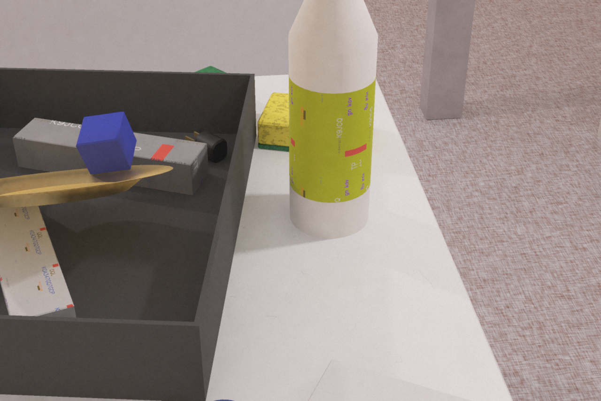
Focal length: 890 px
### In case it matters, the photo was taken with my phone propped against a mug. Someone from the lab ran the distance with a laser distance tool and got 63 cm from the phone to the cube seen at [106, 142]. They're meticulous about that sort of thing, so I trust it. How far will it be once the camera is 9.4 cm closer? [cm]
53.6 cm

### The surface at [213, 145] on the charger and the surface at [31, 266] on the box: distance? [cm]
about 20.2 cm

